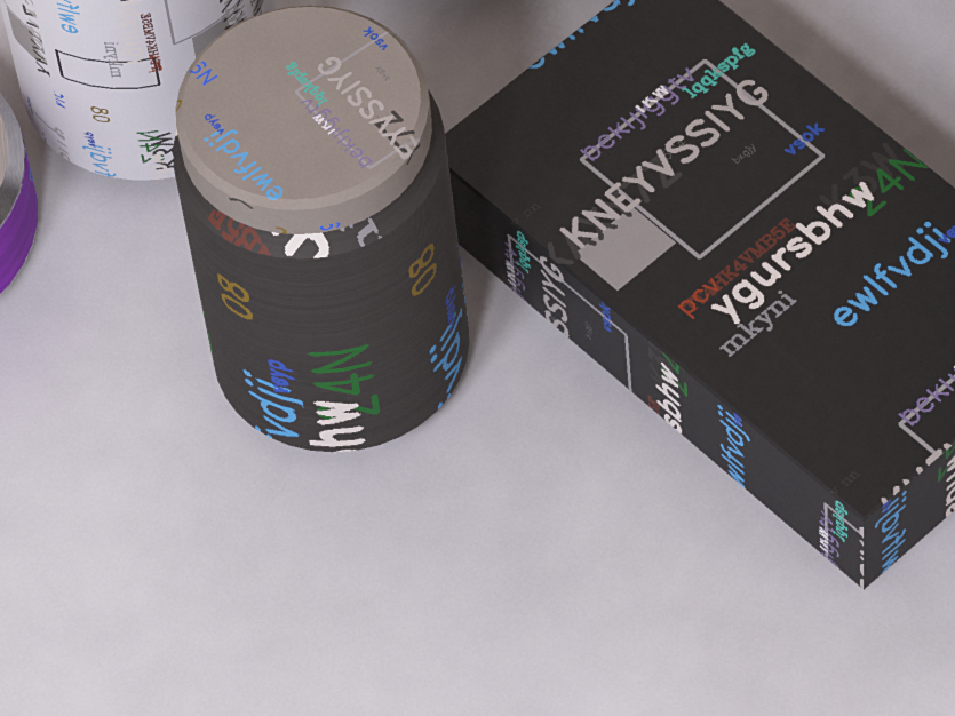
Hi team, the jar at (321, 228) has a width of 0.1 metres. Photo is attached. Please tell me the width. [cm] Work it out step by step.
Actual size = 10.0 cm (your figure)
No estimate is needed, so the answer is 10.0 cm.
